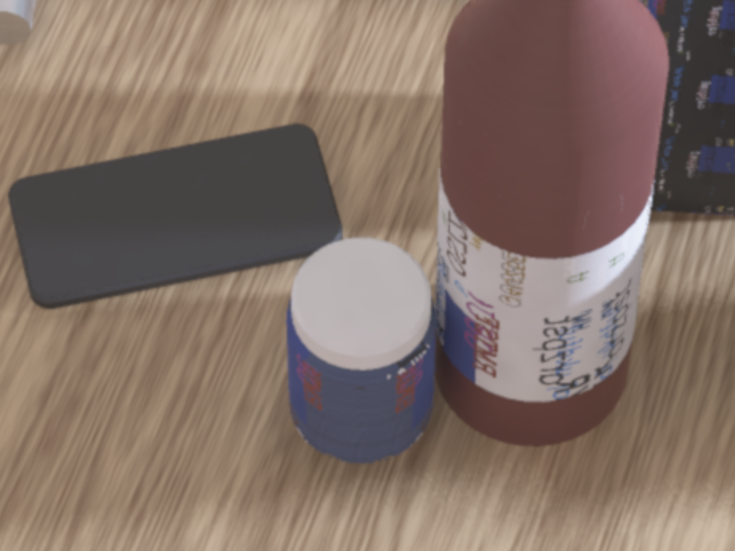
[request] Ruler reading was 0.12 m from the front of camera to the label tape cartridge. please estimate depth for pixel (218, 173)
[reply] Estimated at 1.58 m.
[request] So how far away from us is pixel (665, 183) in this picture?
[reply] I'd say 1.56 m.
